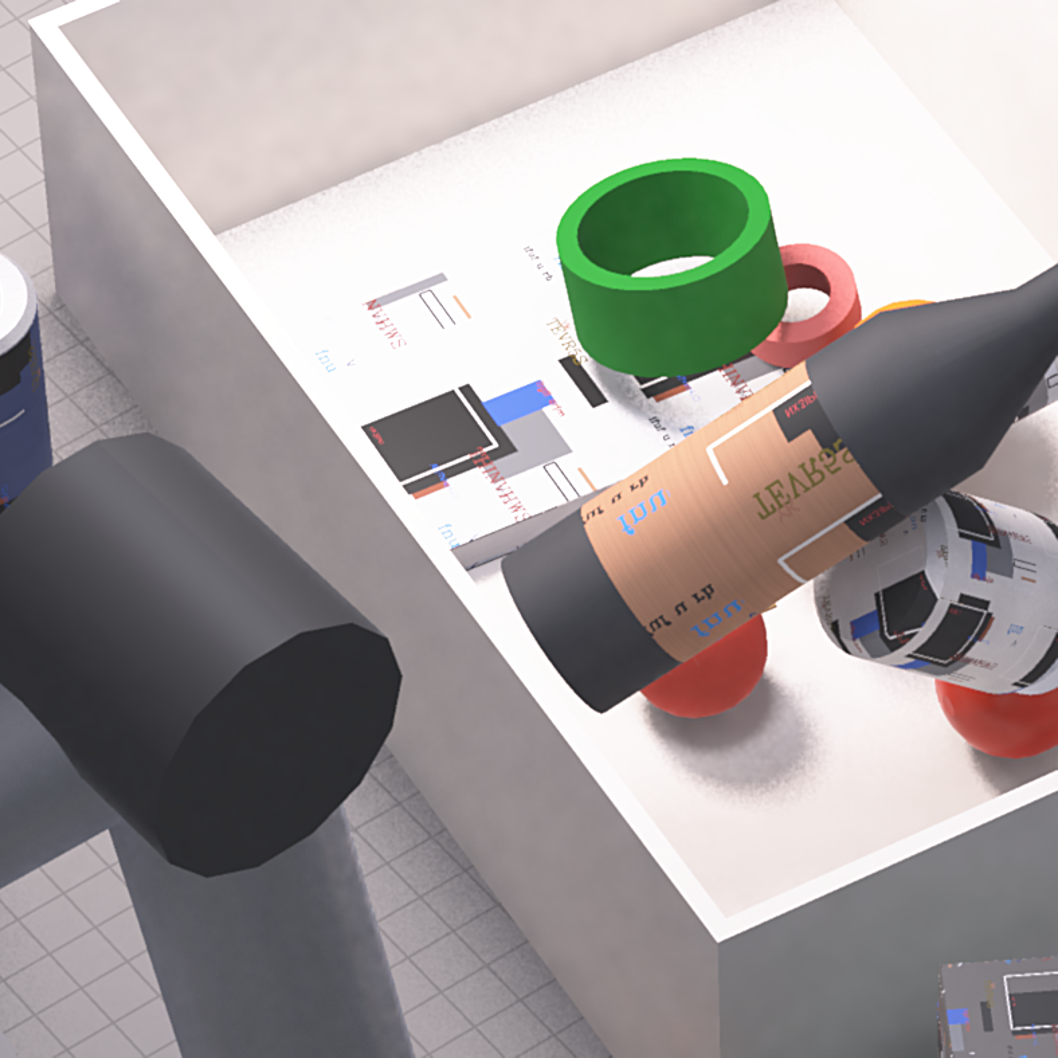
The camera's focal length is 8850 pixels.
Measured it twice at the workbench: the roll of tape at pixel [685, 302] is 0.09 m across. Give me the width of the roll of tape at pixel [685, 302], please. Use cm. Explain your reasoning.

Physical size ≈ 9.0 cm (from the question)
So the width is 9.0 cm.
